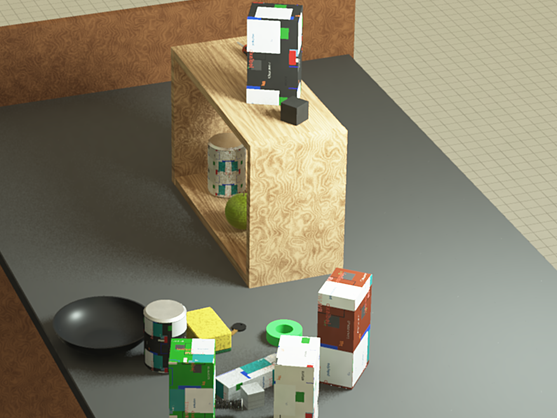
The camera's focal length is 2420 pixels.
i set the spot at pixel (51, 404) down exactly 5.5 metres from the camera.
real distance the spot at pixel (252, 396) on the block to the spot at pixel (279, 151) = 0.5 metres.
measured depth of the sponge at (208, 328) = 4.3 metres.
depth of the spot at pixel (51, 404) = 5.5 metres.
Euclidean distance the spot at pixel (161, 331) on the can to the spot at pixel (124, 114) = 1 metre.
